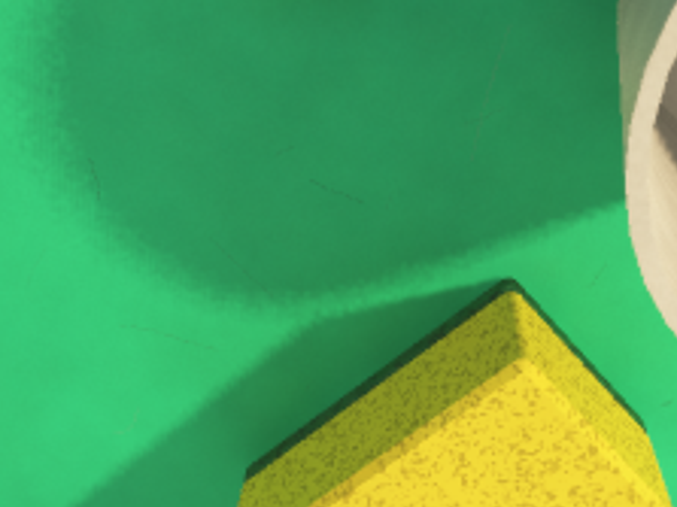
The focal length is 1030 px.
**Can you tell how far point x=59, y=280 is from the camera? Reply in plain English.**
About 0.249 m from the camera.

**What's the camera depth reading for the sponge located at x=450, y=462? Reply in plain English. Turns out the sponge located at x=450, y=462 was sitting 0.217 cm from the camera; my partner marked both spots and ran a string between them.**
About 0.217 m, going by the photo. Is 0.217 cm a typo?

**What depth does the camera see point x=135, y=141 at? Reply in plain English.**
0.233 m from the camera.

